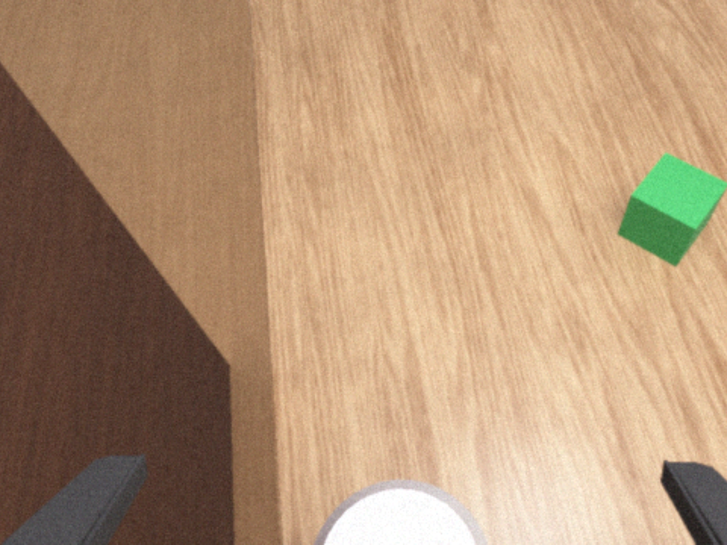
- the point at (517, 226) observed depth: 0.396 meters
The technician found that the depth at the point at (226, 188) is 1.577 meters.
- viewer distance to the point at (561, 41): 0.474 meters
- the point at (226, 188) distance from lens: 1.577 meters
